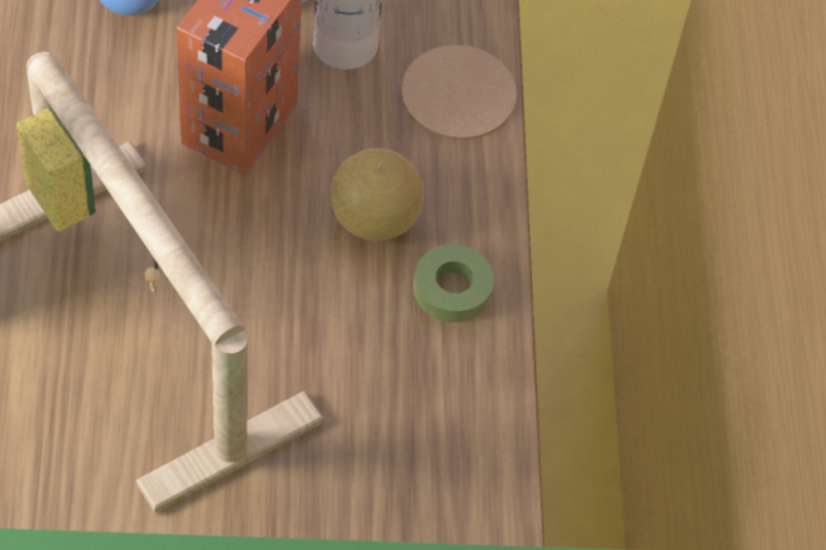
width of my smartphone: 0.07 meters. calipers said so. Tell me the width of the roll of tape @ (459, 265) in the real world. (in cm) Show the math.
Depth: about 177.4 cm
Opposite edges: (415, 277), (491, 288)
Size in pixels = sqrt((491 - 415)^2 + (288 - 277)^2) = 77 px
Focal length: about 2100 px
Real size = depth * size in pixels / focal length = 177.4 * 77 / 2100 = 6.5 cm
